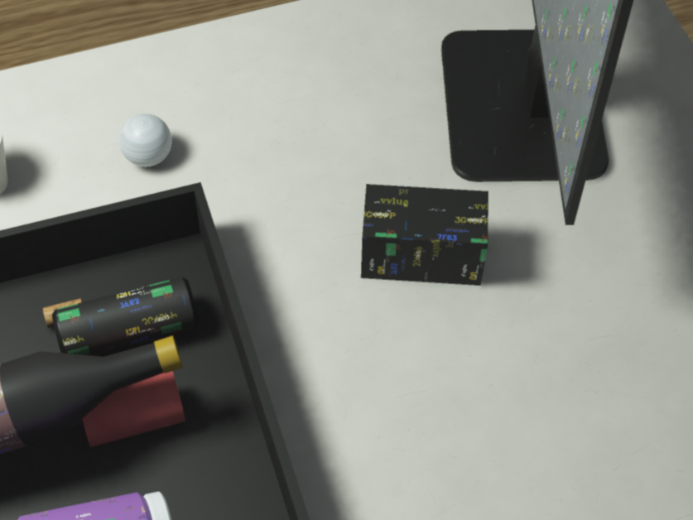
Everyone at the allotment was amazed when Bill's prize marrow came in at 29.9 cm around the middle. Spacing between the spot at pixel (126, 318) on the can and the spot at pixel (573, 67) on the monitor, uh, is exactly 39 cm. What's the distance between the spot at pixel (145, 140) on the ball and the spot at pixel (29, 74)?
17.5 cm
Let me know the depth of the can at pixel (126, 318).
99.4 cm
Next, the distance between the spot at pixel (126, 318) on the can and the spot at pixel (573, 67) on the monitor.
39 cm
